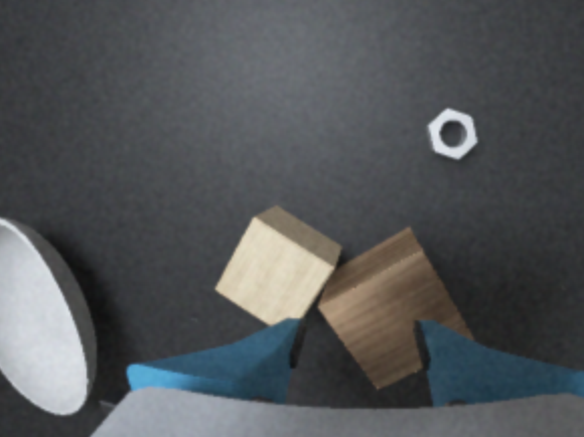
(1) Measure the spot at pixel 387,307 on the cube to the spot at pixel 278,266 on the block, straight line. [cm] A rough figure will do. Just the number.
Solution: 4
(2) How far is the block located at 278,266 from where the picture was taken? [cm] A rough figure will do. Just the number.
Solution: 14
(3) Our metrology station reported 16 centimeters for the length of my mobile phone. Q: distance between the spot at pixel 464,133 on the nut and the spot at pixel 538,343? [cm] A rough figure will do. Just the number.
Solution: 12
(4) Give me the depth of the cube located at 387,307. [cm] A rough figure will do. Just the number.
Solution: 13
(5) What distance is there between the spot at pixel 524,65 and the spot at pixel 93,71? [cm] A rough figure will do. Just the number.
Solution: 23
